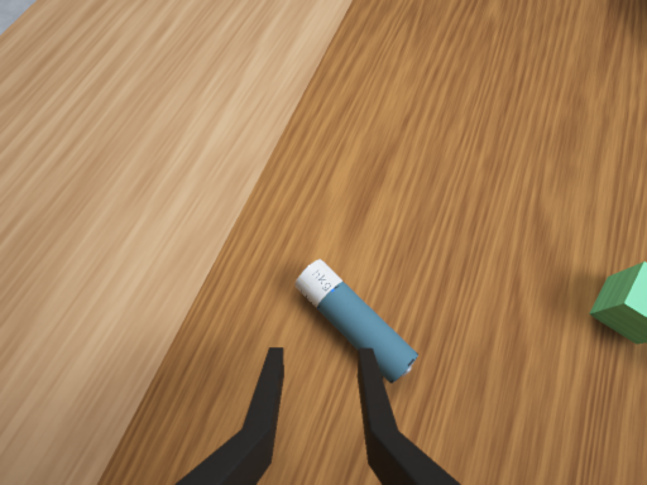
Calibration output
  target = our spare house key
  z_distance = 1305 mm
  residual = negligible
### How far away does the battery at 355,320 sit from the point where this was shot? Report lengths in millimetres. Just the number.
137

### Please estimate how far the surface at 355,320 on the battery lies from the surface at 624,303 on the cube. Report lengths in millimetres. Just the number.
93

